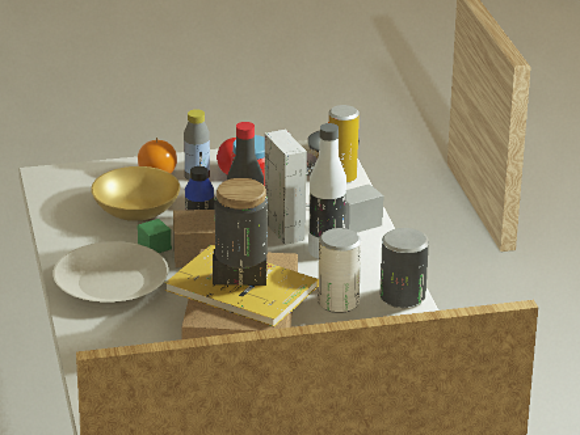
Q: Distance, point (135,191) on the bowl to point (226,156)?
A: 0.17 metres
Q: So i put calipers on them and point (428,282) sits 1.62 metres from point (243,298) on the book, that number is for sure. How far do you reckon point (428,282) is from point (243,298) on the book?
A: 1.62 metres
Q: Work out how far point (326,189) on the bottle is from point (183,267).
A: 0.26 metres
